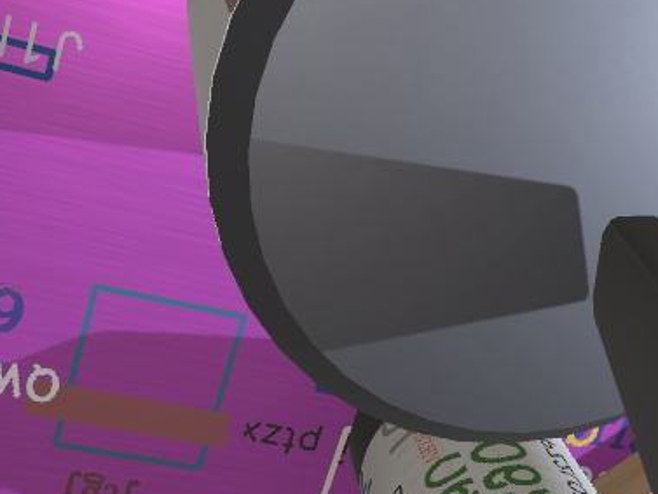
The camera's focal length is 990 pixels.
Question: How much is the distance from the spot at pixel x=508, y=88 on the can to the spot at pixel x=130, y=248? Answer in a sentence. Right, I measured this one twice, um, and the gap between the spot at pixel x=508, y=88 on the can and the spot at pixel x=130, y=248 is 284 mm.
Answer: It comes to 284 mm.

